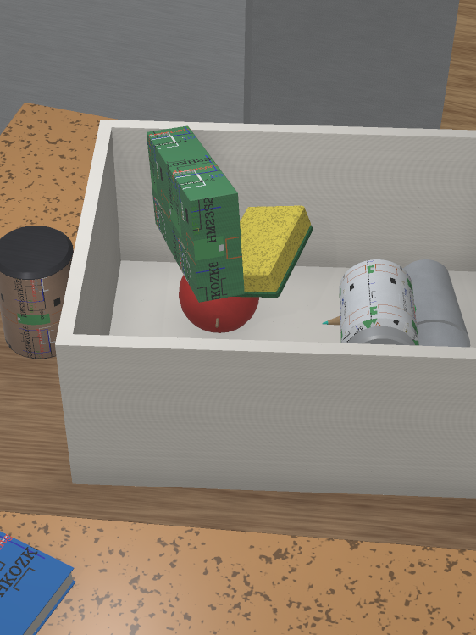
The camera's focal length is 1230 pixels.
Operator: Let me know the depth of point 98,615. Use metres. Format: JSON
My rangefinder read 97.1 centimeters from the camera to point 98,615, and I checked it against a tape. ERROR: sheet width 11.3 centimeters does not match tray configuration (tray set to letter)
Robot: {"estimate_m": 0.971}
